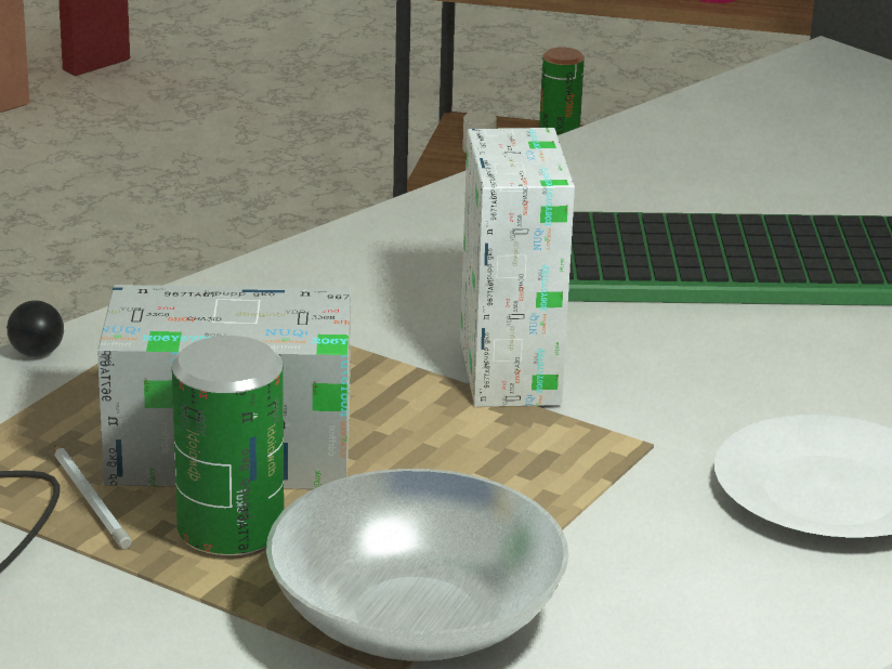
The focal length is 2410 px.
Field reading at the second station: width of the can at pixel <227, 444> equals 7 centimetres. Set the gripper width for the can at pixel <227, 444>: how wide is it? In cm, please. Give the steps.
Actual span = 7.0 cm (given)
No estimate is needed, so the answer is 7.0 cm.
